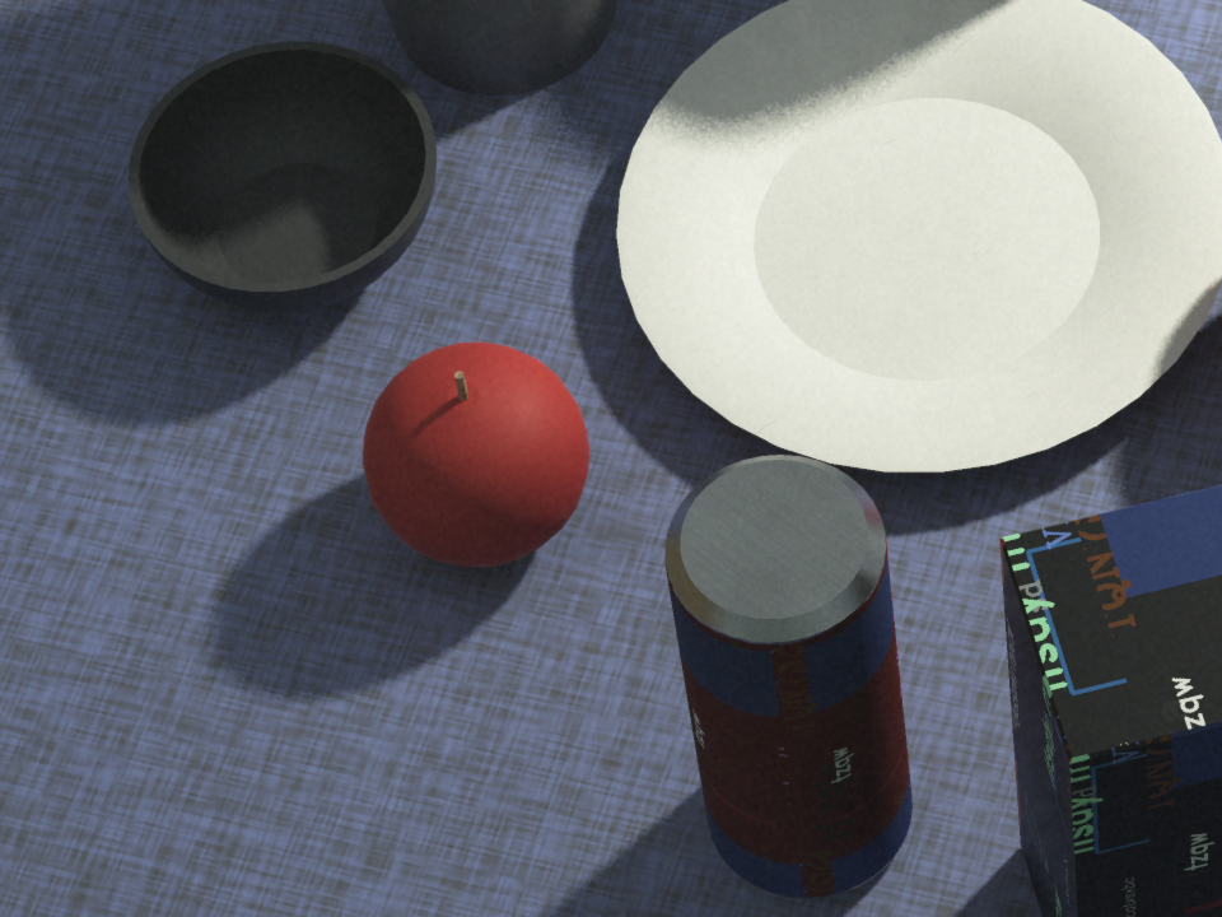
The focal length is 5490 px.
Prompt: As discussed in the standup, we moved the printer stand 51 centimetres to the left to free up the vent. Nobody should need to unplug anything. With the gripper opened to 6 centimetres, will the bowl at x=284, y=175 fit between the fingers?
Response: no

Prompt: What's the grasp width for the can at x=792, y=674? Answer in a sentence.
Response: It's about 5 centimetres across.

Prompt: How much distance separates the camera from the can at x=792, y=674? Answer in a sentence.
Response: Its depth is about 131 centimetres.

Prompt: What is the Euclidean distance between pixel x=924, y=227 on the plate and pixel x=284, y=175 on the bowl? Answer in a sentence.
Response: My estimate is 18 centimetres.

